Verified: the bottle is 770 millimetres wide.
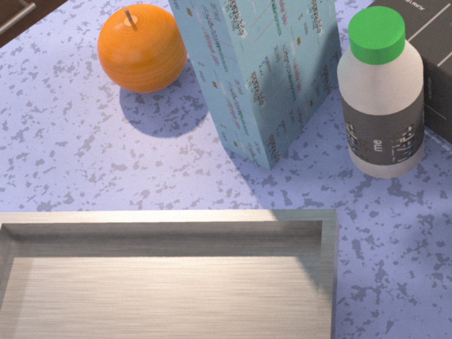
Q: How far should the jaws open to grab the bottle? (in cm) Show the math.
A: 770 millimetres can't be right, so I'll go by the picture.
Distance from the camera ≈ 48.6 cm
Endpoints: (340, 93), (423, 90)
Size in the image = √((423 - 340)² + (93 - 90)²) = 83 px
Focal length ≈ 860 px
Actual size = distance from the camera · size in the image / focal length = 48.6 · 83 / 860 = 4.7 cm
